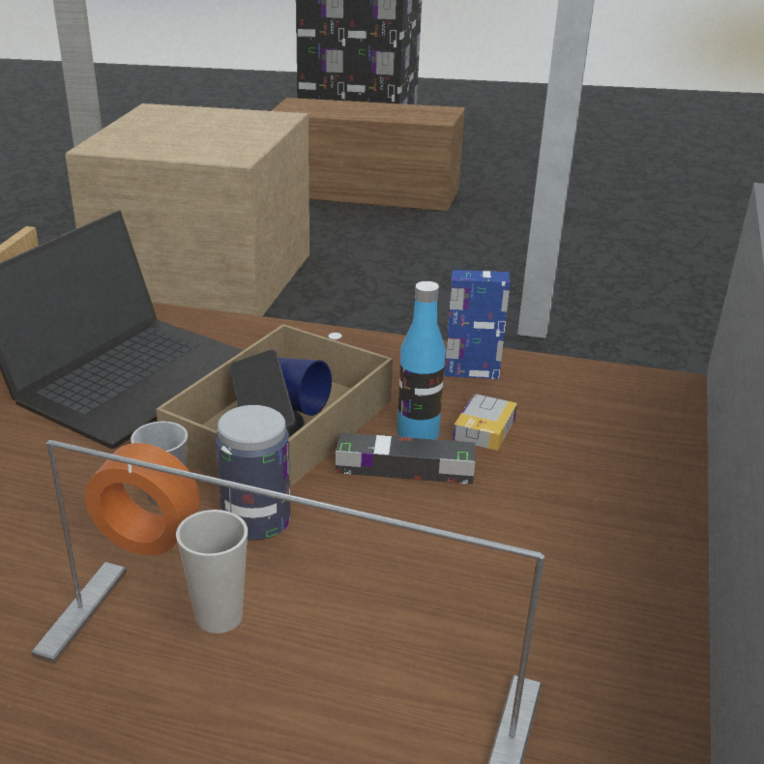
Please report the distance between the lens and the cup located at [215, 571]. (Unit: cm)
92cm

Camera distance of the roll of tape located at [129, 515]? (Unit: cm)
106.4cm

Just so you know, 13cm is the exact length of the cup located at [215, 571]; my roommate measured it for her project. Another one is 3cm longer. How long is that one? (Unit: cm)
16cm

